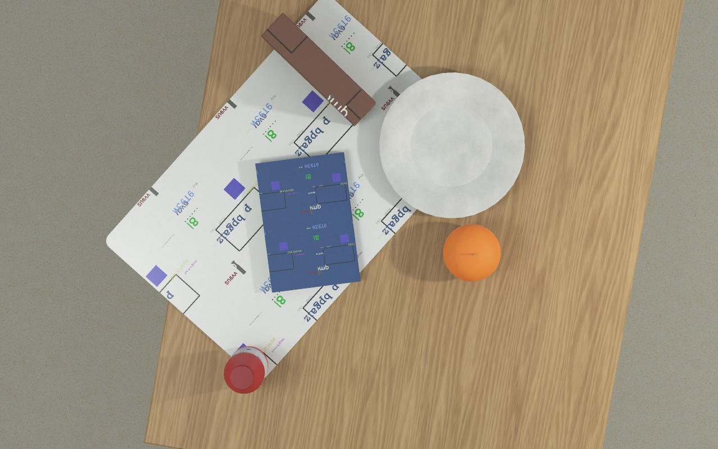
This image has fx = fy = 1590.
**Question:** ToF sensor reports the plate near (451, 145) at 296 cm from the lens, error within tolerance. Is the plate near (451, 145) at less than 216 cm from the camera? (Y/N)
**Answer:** N

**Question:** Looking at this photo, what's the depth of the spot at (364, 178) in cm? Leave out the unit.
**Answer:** 297

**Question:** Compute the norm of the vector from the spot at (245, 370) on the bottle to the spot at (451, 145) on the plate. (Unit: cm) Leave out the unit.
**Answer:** 57

